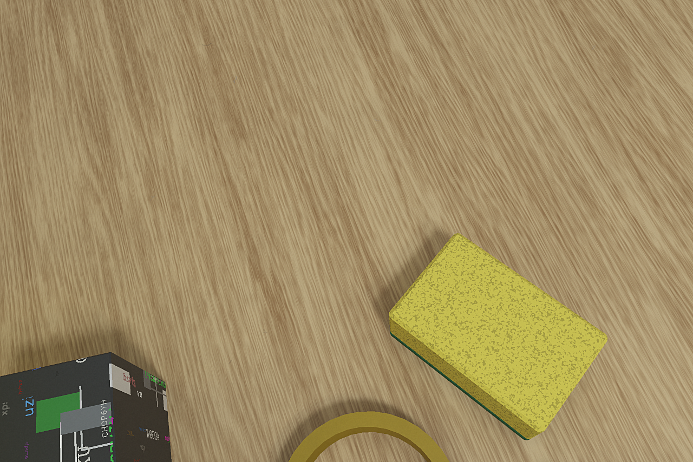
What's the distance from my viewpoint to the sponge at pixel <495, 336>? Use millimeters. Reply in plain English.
Measured from the camera, the sponge at pixel <495, 336> is 321 mm away.
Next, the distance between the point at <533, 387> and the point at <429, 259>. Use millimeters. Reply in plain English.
In the real scene, the point at <533, 387> and the point at <429, 259> are separated by 103 mm, point to point.
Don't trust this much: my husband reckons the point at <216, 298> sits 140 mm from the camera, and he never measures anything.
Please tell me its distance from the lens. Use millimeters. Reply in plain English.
The depth at the point at <216, 298> is 384 mm.
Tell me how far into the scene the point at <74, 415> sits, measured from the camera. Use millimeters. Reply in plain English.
The point at <74, 415> has a depth from the camera of 284 mm.
